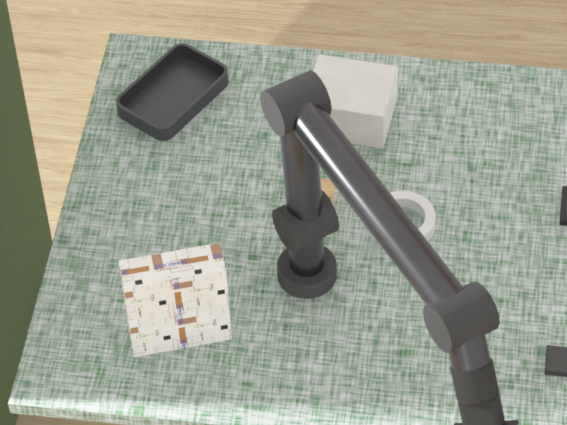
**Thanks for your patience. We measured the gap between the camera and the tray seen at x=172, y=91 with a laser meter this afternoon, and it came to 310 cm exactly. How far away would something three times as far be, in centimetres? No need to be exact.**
930 cm

